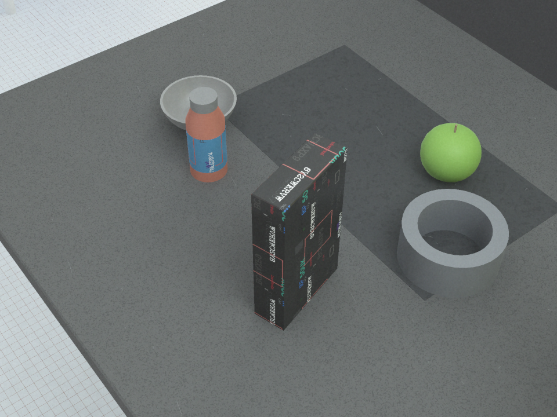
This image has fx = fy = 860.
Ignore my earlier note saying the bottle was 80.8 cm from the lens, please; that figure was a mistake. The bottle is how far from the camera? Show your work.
Actual size ~ 4.3 cm
Edge pixels: (186, 135), (225, 133)
Size in the image = sqrt((225 - 186)**2 + (135 - 133)**2) = 39 px
Distance from the camera = focal length * actual size / size in the image = 860 * 4.3 / 39 = 94.8 cm
